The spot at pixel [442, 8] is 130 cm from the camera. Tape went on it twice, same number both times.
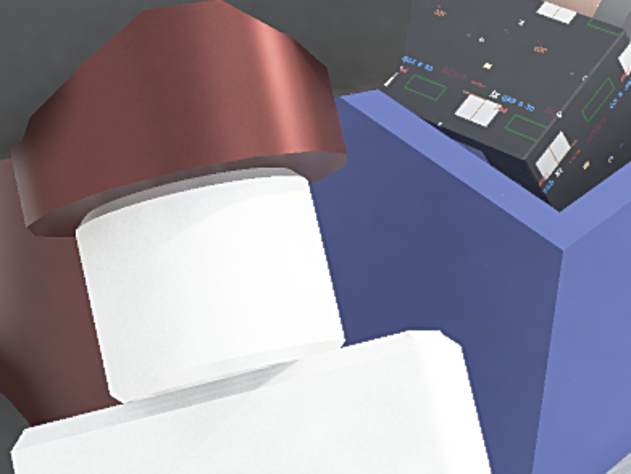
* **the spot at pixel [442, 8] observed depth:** 130 cm.
